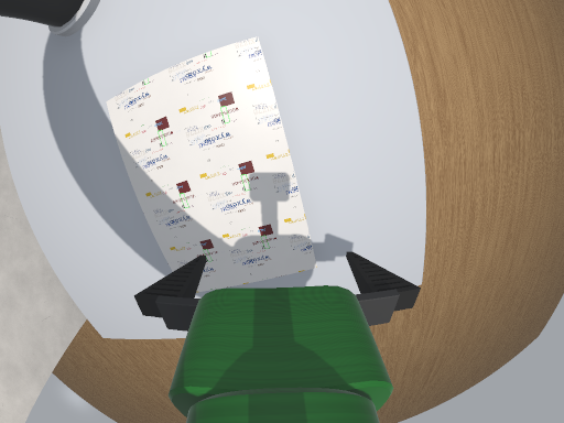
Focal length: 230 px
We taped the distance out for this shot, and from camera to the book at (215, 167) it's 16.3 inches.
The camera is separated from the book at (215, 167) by 16.3 inches.
